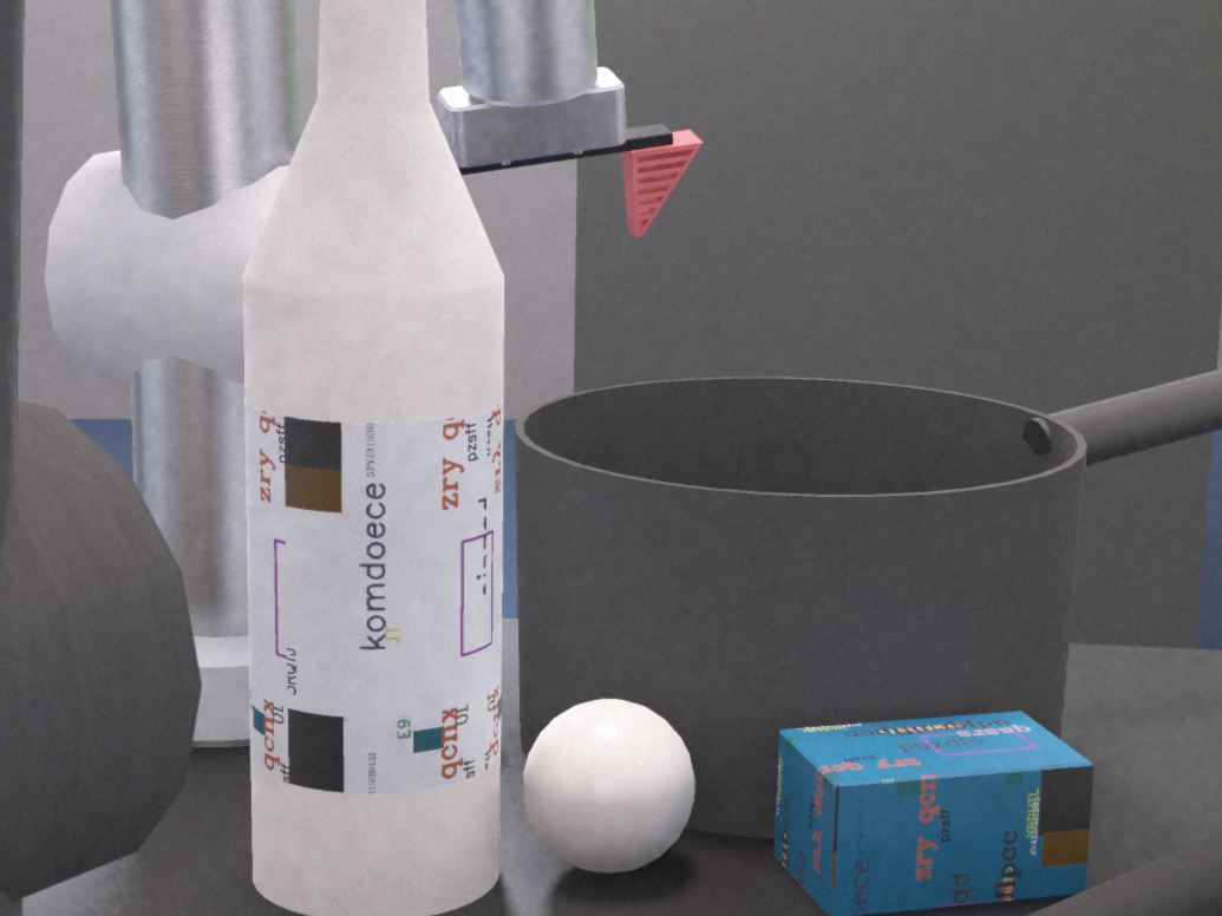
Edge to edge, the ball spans 5.2 cm.
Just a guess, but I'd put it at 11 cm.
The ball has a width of 5.2 cm.
